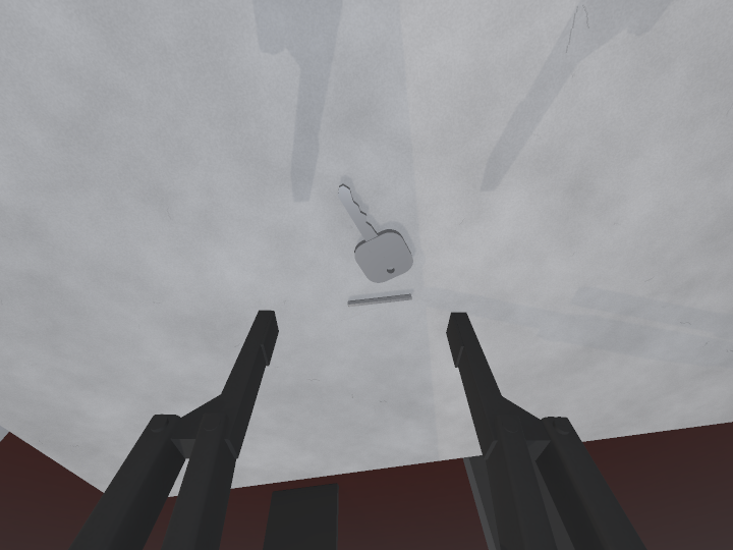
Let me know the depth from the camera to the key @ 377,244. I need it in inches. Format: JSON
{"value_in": 6.1}
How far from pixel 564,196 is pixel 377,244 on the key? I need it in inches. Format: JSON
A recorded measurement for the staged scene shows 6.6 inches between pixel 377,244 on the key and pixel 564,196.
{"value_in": 6.6}
